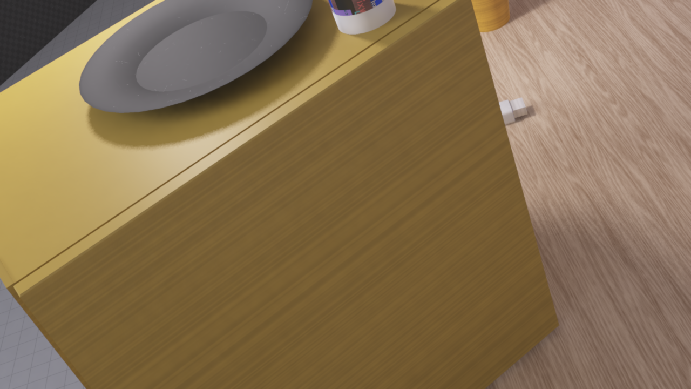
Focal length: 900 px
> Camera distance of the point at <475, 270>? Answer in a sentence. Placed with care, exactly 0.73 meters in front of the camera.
The answer is 0.73 meters.
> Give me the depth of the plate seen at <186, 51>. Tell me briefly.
0.686 meters from the camera.
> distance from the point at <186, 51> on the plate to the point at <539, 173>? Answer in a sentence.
I get 0.469 meters.
